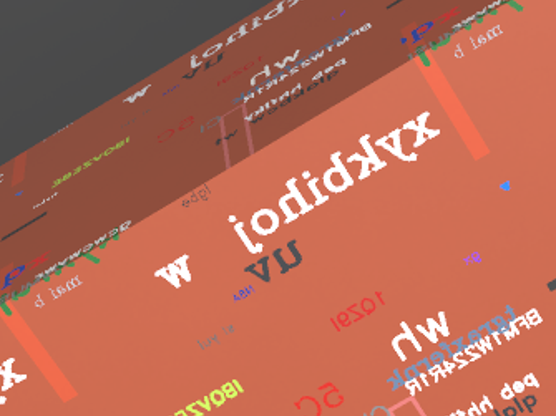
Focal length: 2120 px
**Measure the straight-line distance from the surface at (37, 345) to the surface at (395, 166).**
6cm

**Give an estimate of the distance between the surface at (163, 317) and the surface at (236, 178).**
2.4cm

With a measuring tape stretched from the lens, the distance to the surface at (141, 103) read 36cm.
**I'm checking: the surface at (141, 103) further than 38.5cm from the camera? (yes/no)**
no

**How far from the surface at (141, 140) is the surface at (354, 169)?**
4.8cm

